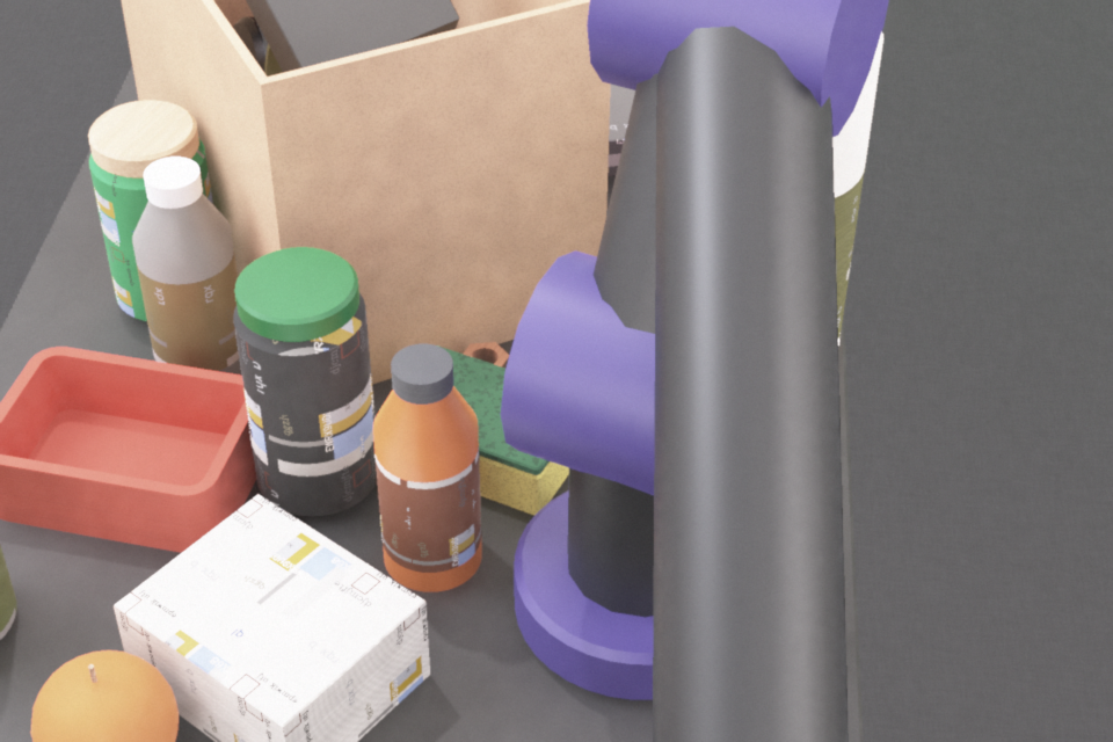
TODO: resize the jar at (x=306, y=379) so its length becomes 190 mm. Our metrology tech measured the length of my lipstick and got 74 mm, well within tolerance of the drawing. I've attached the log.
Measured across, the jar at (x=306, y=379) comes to 65 mm.
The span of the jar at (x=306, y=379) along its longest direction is 148 mm.
